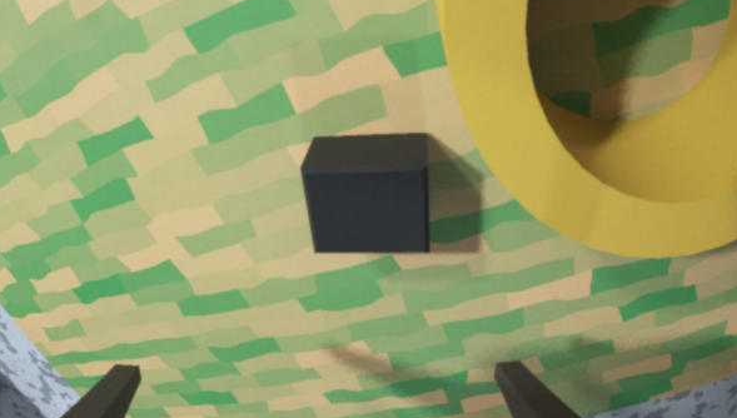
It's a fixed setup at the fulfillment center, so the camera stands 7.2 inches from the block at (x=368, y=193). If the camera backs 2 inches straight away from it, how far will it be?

9.2 inches

